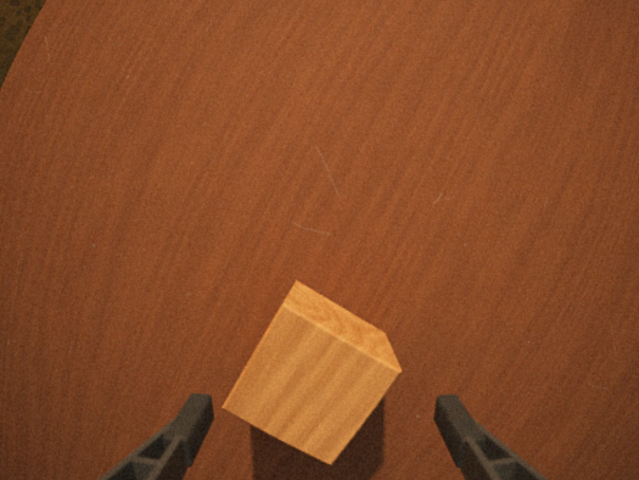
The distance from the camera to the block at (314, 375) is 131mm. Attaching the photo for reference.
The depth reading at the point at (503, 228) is 175mm.
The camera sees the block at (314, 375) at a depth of 131mm.
